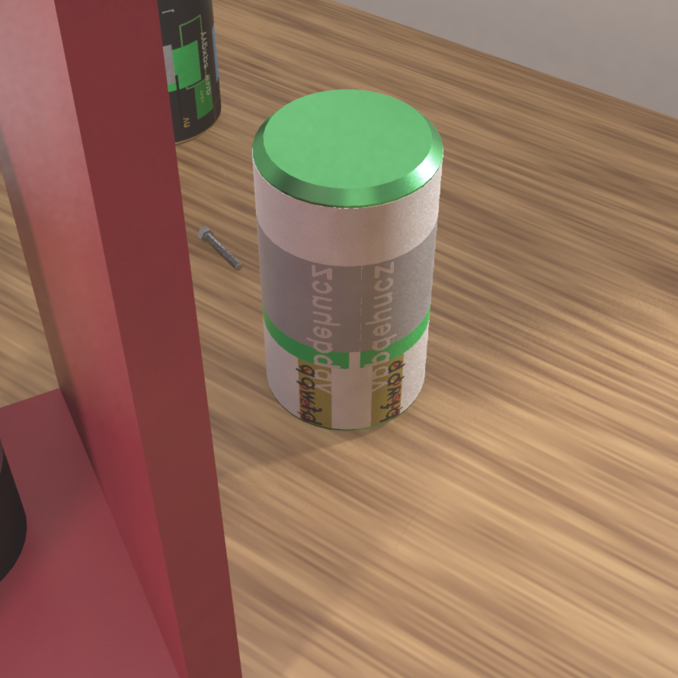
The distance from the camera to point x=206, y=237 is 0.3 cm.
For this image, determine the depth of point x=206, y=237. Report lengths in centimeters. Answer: Roughly 52 cm. The 0.3 cm figure must have the wrong number or unit.
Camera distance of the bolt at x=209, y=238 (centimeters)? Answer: 51.9 cm.
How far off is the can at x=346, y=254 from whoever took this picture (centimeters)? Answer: 37.1 cm.
